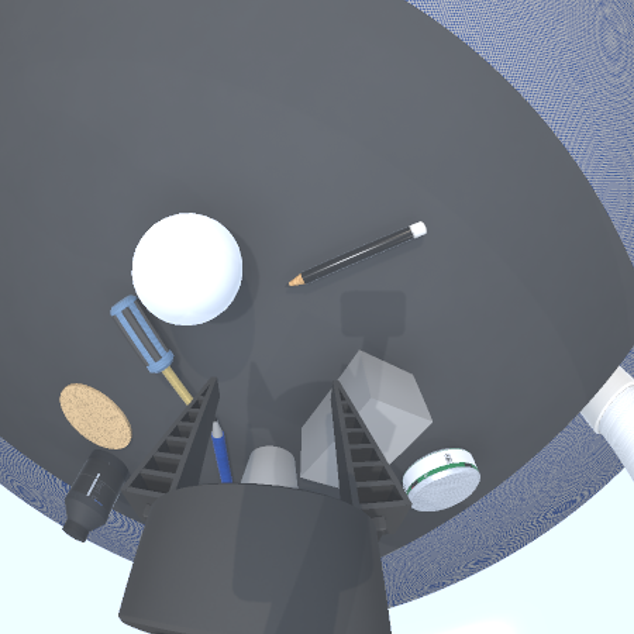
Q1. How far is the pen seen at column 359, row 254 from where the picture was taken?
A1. approximately 7.9 inches

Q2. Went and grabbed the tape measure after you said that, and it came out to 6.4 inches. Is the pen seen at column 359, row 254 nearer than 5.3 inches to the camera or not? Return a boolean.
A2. false

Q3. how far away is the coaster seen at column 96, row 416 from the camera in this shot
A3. approximately 8.7 inches

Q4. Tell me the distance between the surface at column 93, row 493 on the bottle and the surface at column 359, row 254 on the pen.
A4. approximately 11.7 inches

